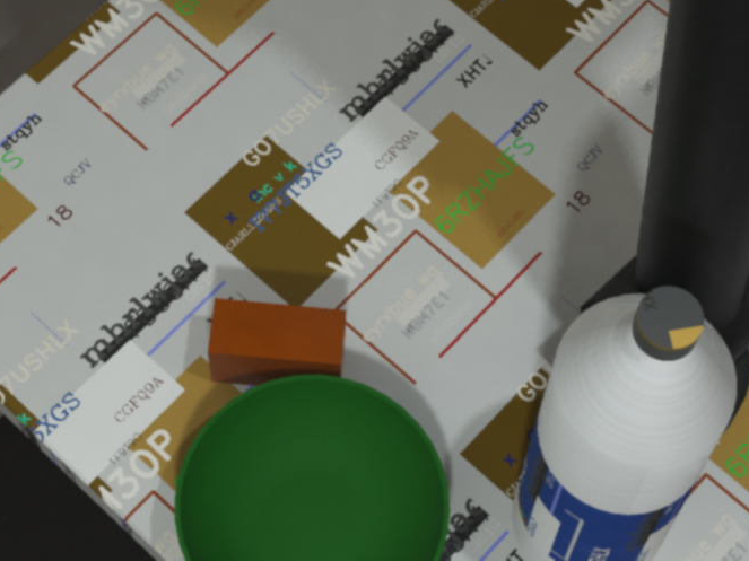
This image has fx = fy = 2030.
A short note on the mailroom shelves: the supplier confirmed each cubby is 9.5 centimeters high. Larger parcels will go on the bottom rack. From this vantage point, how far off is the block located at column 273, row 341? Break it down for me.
Physical size ≈ 7.9 cm
Edge pixels: (209, 339), (344, 352)
Size in the image = √((344 - 209)² + (352 - 339)²) = 136 px
Depth = focal length · physical size / size in the image = 2030 · 7.9 / 136 = 117.9 cm
